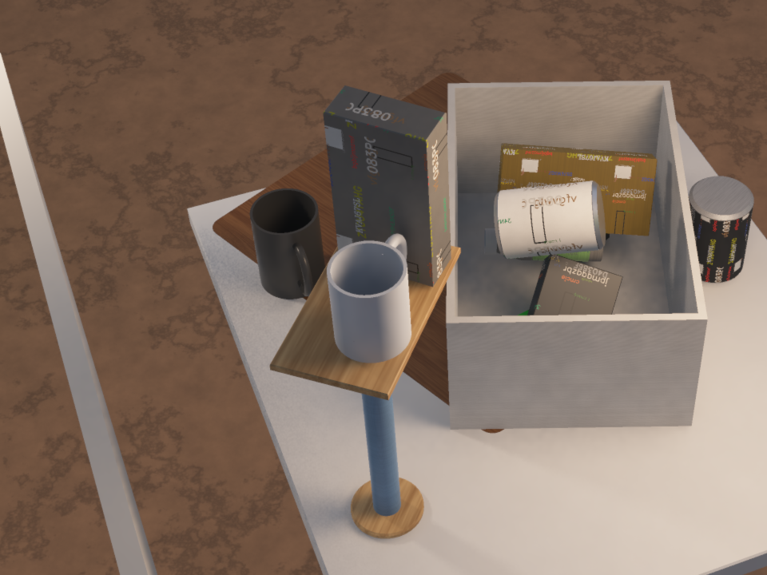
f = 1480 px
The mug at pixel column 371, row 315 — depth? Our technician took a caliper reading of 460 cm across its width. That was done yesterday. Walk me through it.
460 cm can't be right, so I'll go by the picture.
Real span ≈ 6.5 cm
Edges: (330, 301), (409, 297)
Apparent span = sqrt((409 - 330)^2 + (301 - 297)^2) = 79 px
Depth = focal length * real span / apparent span = 1480 * 6.5 / 79 = 121.8 cm
